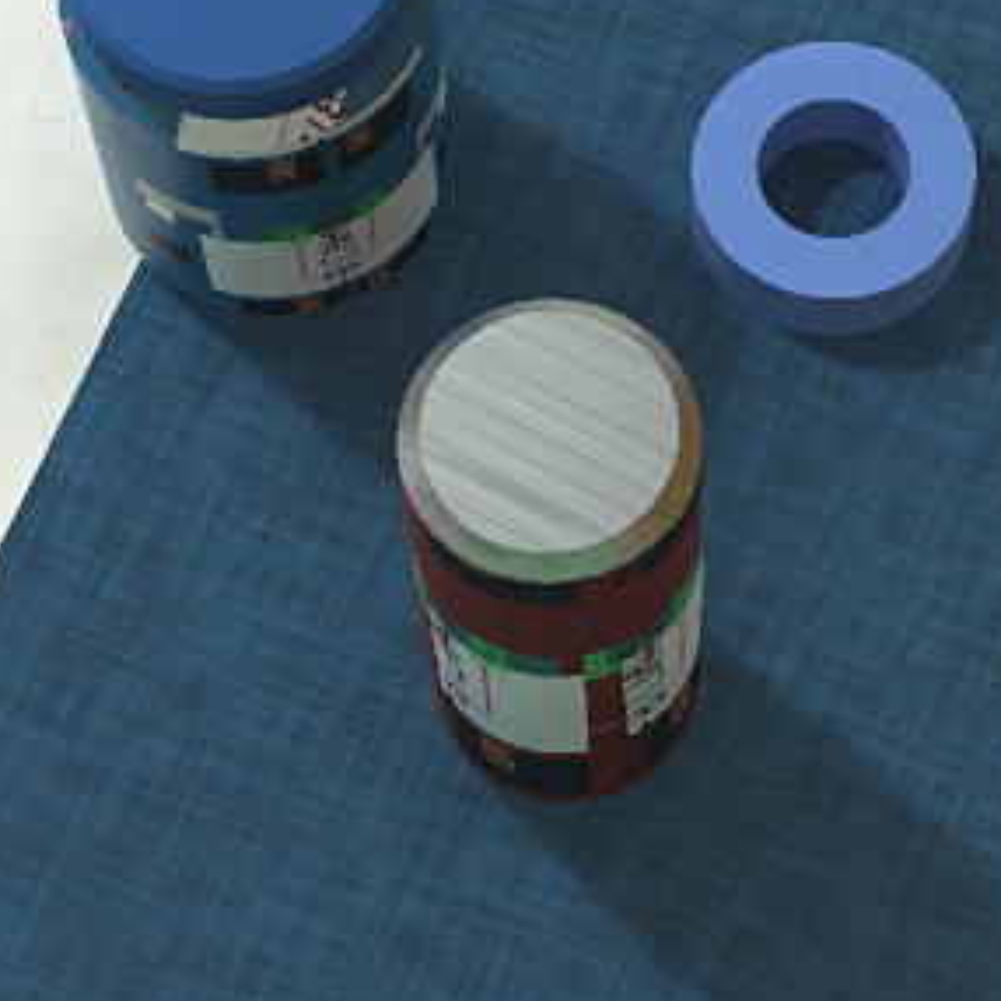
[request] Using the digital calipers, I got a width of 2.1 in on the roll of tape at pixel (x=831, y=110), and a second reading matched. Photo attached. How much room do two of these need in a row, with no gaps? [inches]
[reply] 4.2 in
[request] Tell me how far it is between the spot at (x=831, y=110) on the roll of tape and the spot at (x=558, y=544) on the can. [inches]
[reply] 7 in
